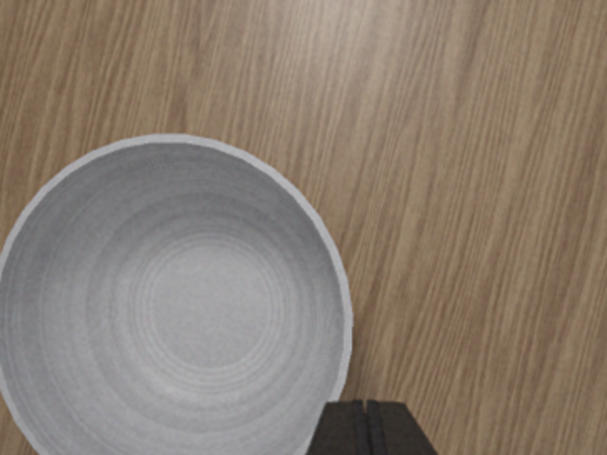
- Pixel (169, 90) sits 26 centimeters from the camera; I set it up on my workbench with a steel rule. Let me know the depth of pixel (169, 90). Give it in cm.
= 26
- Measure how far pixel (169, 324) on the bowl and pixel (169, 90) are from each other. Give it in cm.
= 12
